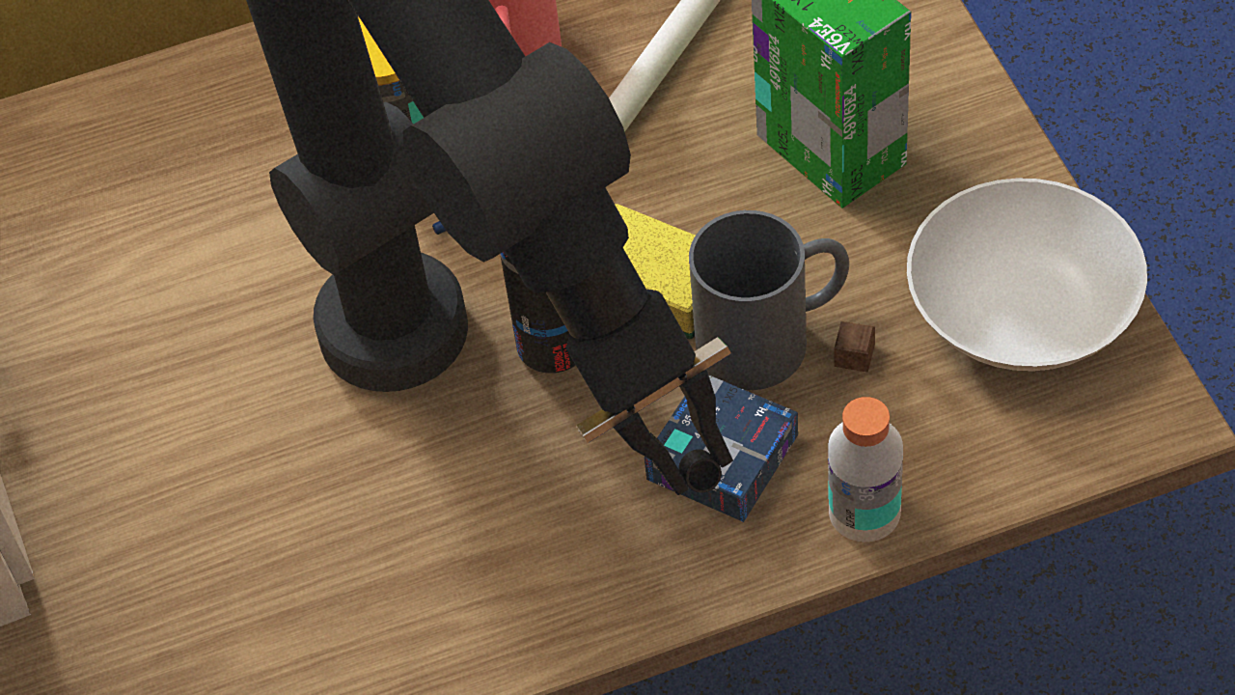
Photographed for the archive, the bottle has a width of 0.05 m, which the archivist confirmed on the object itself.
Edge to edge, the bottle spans 0.05 m.
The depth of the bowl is 1.91 m.
